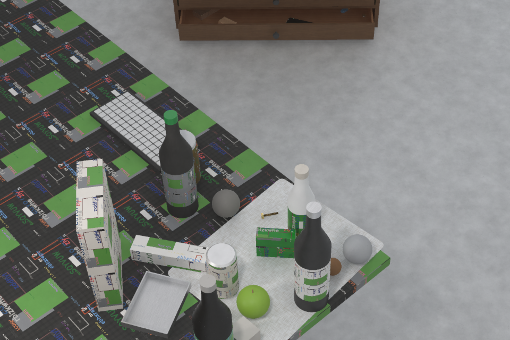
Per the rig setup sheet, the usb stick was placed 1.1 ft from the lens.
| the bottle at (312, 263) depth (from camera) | 5.8 ft |
